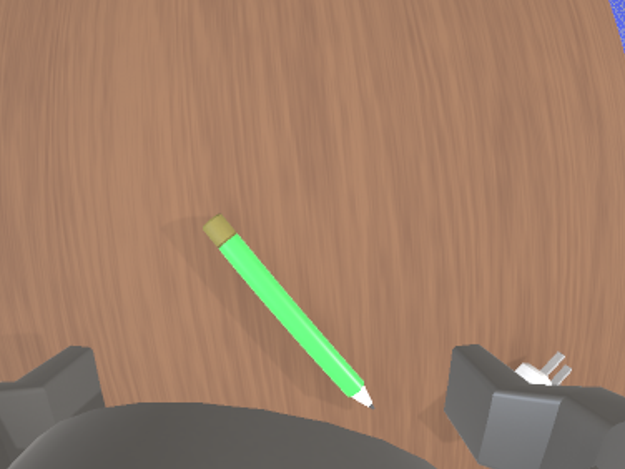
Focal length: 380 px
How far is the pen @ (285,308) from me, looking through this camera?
Around 0.164 metres.
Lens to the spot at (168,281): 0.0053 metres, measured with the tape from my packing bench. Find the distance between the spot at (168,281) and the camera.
About 0.171 metres, going by the photo. Is 0.0053 metres a typo?
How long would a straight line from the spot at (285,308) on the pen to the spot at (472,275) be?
Straight line: 0.096 metres.
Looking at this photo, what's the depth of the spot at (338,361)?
The camera is 0.168 metres from the spot at (338,361).
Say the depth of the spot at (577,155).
It's roughly 0.179 metres from the lens.
